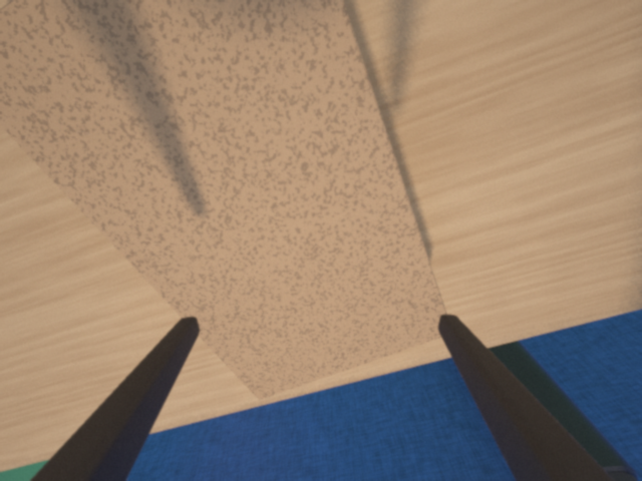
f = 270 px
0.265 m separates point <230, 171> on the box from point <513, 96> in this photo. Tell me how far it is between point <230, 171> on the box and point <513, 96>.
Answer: I'll go with the given 0.265 m.
